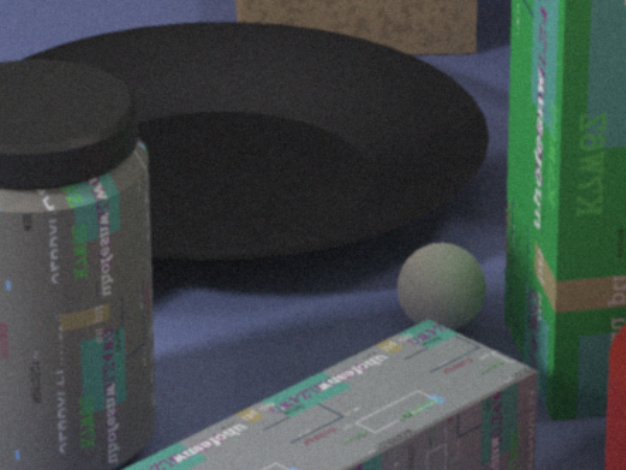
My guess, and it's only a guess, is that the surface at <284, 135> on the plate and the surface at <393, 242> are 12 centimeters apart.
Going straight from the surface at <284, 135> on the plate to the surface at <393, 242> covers 9 centimeters.
